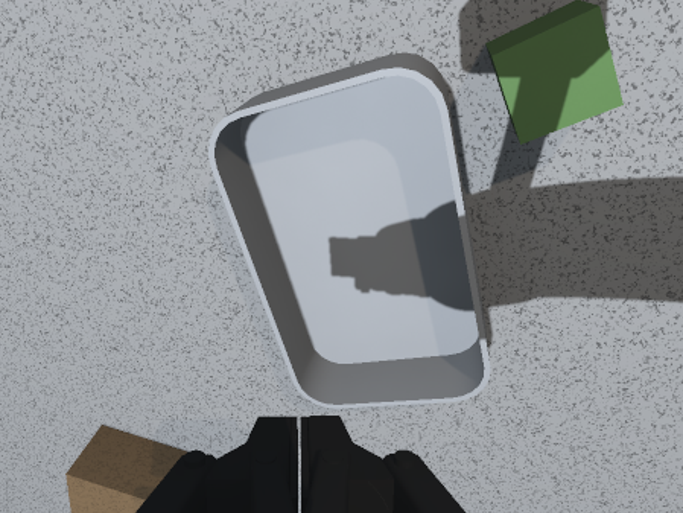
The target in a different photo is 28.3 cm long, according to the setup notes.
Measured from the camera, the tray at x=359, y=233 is 25.6 cm away.
